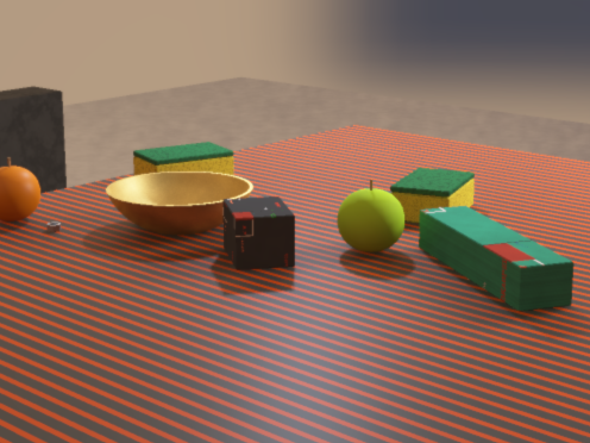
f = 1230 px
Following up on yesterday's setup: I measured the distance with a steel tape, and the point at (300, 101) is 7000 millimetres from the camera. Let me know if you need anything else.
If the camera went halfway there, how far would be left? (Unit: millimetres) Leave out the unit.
3500

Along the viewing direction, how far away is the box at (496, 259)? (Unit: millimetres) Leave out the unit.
1054

